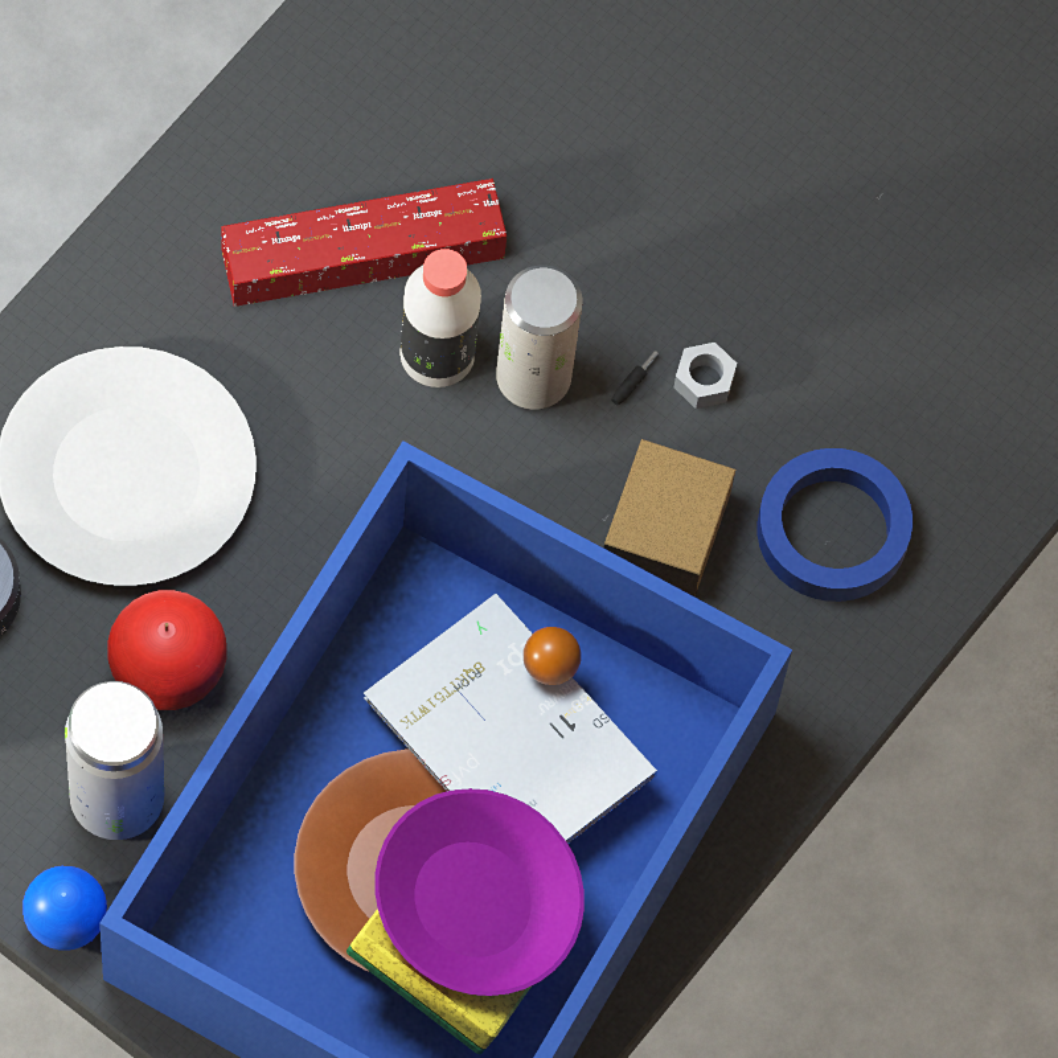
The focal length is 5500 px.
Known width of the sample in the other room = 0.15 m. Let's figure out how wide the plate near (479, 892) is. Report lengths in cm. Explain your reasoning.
Distance ~ 365.6 cm
Edge pixels: (403, 815), (554, 967)
Size in the image = sqrt((554 - 403)**2 + (967 - 815)**2) = 214 px
True size = distance * size in the image / focal length = 365.6 * 214 / 5500 = 14.2 cm
